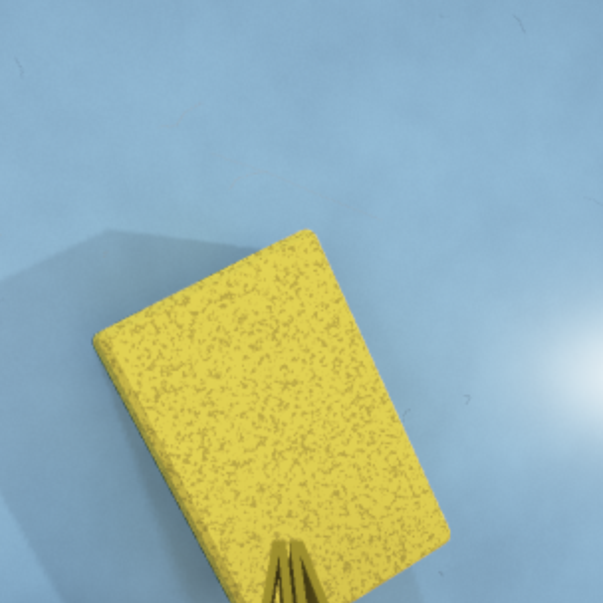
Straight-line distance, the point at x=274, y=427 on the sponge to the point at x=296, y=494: 1.9 cm.
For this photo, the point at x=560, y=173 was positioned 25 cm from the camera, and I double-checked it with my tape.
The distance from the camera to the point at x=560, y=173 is 25 cm.
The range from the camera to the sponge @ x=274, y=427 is 16.9 cm.
